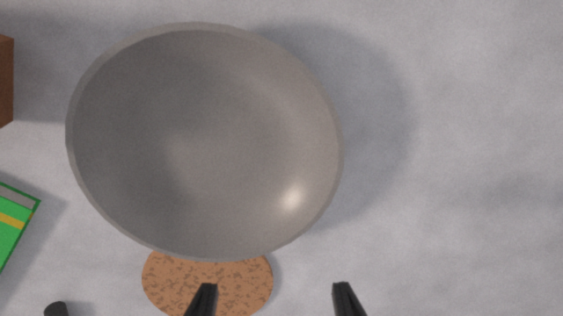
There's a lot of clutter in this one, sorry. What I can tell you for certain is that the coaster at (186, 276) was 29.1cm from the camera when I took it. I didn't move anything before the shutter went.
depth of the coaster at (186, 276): 29.1cm
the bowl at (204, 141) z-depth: 22.8cm
